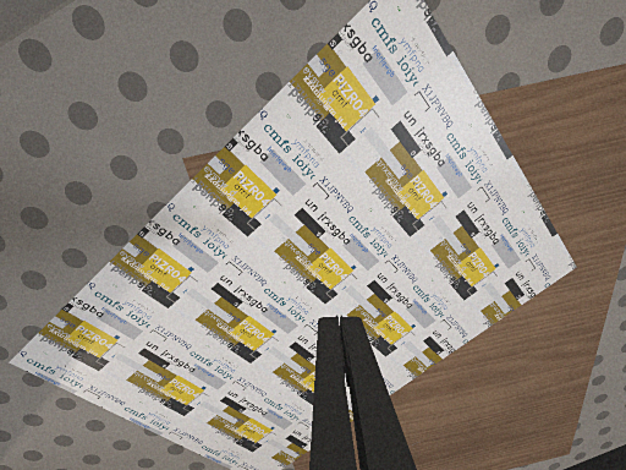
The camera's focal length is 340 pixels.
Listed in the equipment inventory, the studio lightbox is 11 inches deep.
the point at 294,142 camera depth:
7 inches
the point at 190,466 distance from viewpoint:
10 inches
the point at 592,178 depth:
8 inches
